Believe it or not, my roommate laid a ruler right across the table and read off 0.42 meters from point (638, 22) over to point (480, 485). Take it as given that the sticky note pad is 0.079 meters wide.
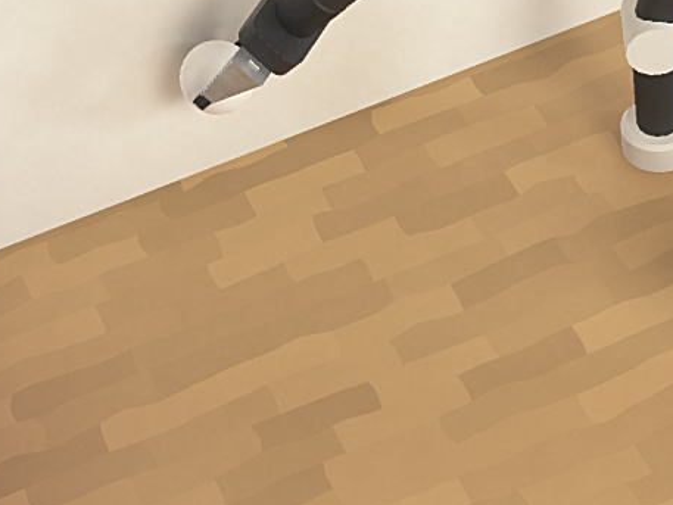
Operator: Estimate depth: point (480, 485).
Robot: around 1.68 meters
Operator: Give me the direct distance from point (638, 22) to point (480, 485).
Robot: 0.42 meters
